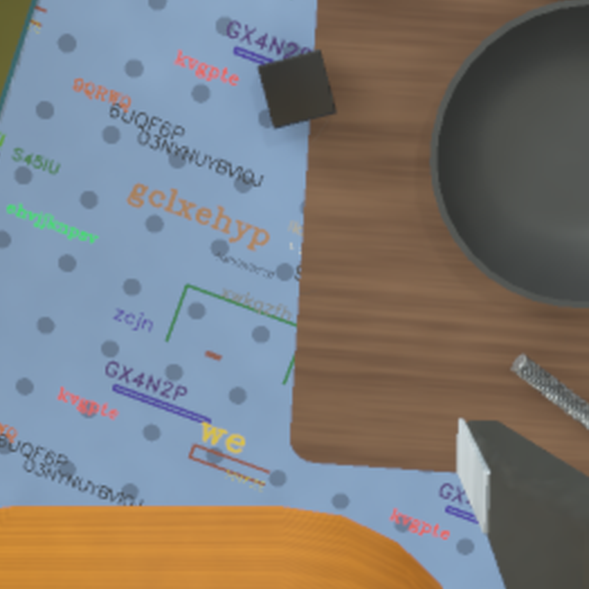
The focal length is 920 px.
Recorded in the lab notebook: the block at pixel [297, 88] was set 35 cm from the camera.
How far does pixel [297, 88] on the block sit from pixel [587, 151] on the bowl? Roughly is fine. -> 12 cm.
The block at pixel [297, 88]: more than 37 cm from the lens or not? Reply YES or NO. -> NO.
